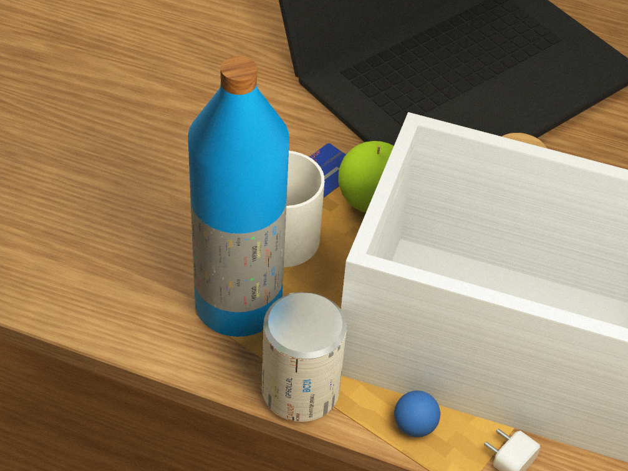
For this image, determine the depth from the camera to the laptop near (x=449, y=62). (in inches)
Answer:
I'd estimate 57.9 inches.
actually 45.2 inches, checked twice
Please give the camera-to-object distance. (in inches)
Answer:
45.2 inches, going by the figure you gave.
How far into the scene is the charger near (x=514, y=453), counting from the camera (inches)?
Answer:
The depth is 33.8 inches.
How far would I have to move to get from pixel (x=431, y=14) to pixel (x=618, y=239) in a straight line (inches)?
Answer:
Straight line: 14.3 inches.
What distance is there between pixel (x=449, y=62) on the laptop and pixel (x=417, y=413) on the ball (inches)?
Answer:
16.1 inches
